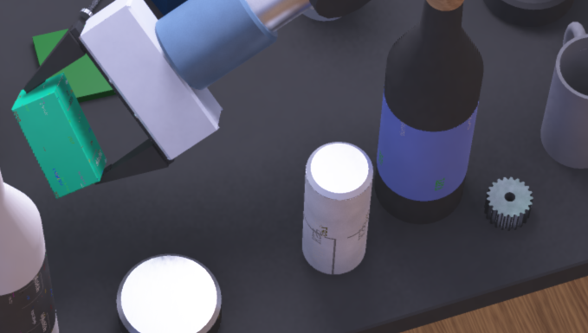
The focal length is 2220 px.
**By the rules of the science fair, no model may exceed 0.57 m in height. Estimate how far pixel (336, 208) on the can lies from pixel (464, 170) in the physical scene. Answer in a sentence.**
From pixel (336, 208) on the can to pixel (464, 170) it is 0.14 m.

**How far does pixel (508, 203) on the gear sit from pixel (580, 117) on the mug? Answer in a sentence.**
A straight line from pixel (580, 117) on the mug to pixel (508, 203) on the gear would be 0.09 m long.

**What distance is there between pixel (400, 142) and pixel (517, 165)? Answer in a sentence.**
Taking depth into account, pixel (400, 142) and pixel (517, 165) are 0.17 m apart.

